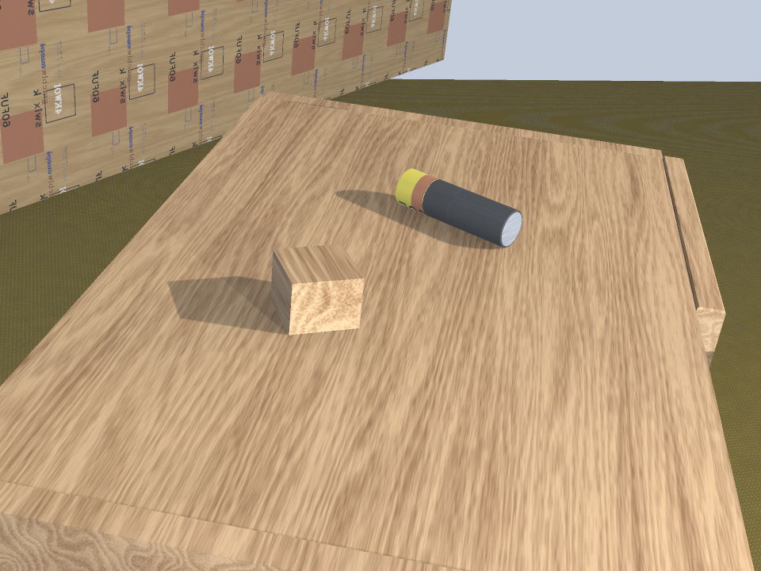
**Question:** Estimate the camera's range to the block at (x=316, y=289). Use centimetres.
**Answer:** 43.3 centimetres

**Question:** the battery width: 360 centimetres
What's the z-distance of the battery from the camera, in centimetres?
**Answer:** 53.9 centimetres

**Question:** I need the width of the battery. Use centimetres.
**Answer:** Roughly 2 centimetres. The 360 centimetres figure must have the wrong number or unit.

